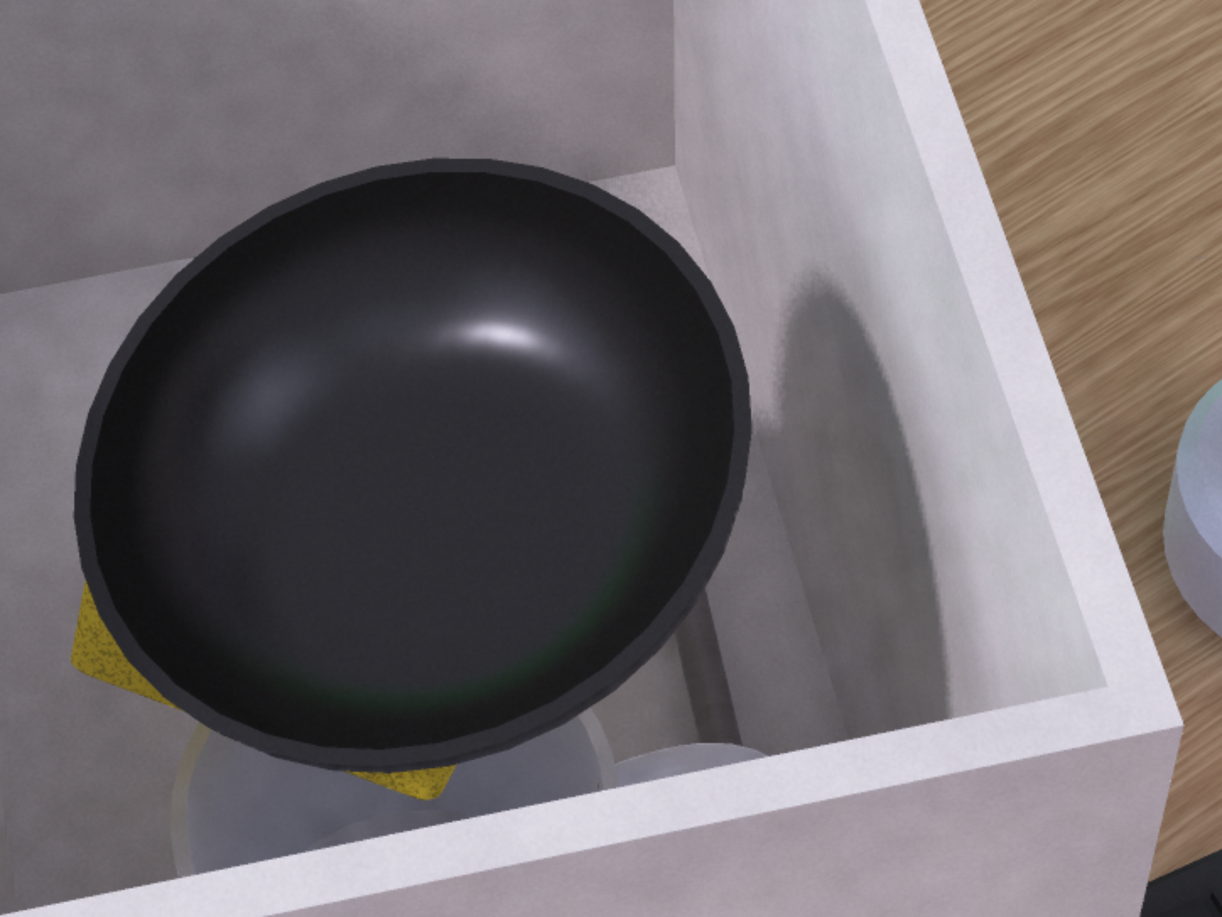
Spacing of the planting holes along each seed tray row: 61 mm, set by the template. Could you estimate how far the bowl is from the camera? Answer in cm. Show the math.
True size ≈ 11.9 cm
Edges: (123, 651), (707, 279)
Size in the image = √((707 - 123)² + (651 - 279)²) = 692 px
Focal length ≈ 3500 px
Depth = focal length × true size / size in the image = 3500 × 11.9 / 692 = 60.2 cm
